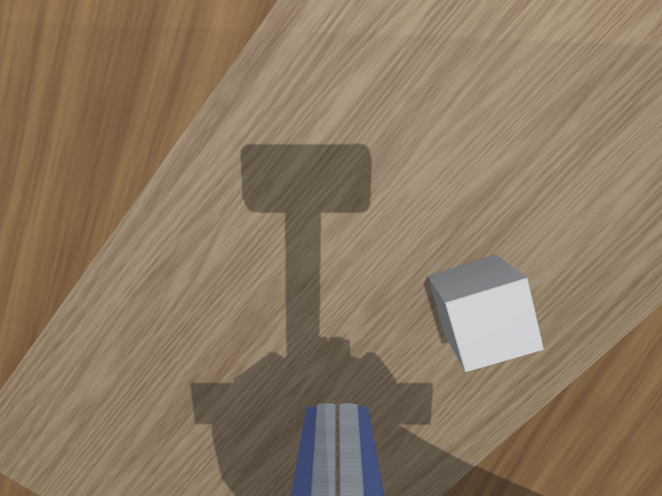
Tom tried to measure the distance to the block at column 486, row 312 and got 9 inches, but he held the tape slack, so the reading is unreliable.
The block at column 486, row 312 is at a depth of 6 inches.
